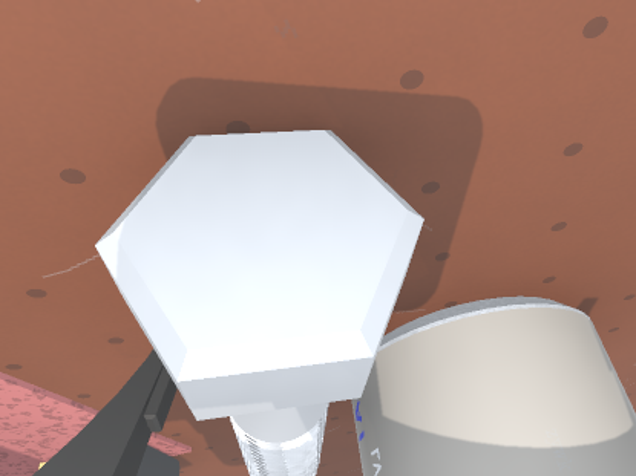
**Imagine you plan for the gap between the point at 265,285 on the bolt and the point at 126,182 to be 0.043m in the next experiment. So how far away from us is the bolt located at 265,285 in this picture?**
0.052m

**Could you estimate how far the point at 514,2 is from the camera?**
0.054m

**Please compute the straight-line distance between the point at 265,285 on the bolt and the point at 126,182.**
0.031m

